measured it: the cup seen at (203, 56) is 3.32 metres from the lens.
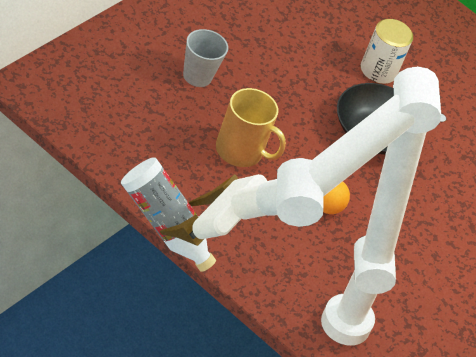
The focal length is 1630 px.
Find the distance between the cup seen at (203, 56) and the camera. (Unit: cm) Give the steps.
Depth ≈ 332.0 cm (from the question)
No estimate is needed, so the answer is 332.0 cm.
